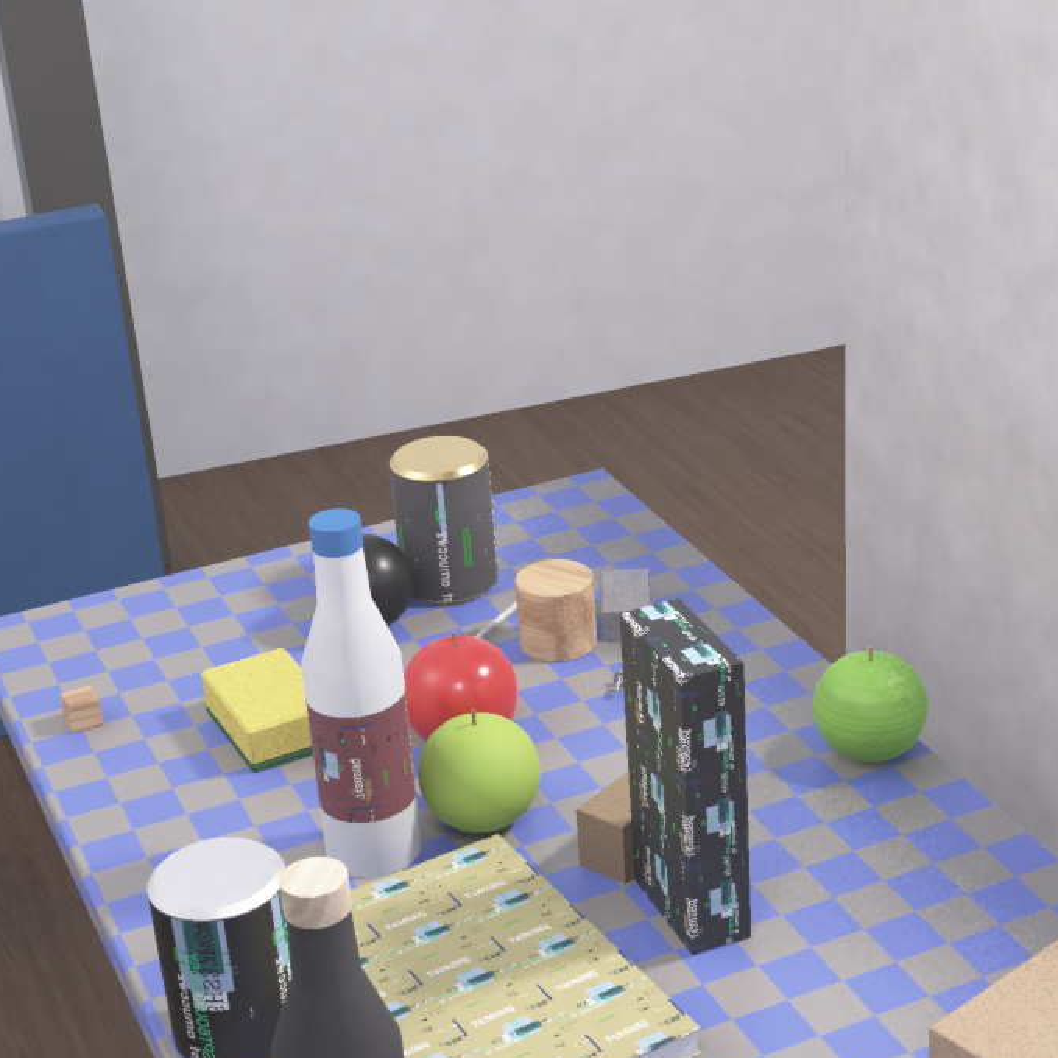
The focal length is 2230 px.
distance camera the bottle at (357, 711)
About 1.32 m.
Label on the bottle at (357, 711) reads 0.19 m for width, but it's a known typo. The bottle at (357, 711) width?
About 0.06 m.
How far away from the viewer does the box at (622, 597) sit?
About 1.63 m.
